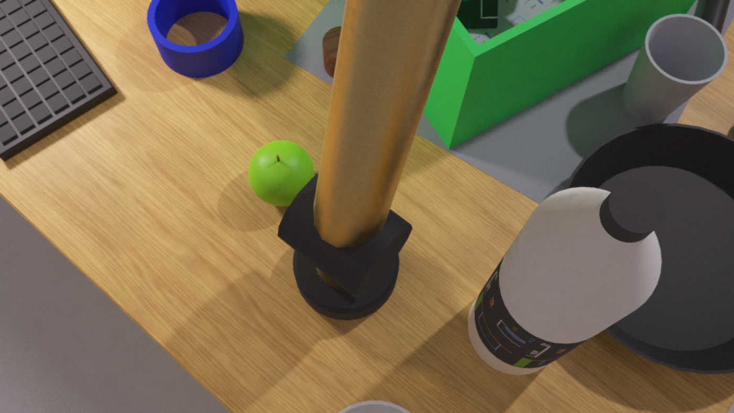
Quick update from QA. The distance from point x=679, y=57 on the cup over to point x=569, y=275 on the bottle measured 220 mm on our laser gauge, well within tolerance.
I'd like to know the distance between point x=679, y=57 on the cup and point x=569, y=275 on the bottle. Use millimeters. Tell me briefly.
It comes to 220 mm.
